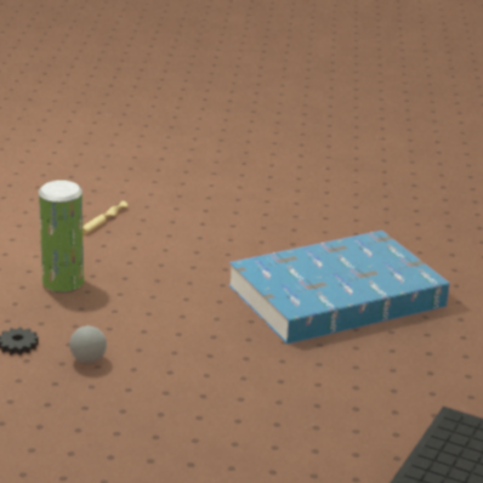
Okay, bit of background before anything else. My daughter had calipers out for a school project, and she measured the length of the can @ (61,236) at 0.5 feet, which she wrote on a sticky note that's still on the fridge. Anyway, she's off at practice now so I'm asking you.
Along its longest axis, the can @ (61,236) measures 0.5 feet.
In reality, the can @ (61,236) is 0.2 feet wide.
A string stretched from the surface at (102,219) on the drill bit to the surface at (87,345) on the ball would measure 1.3 feet.
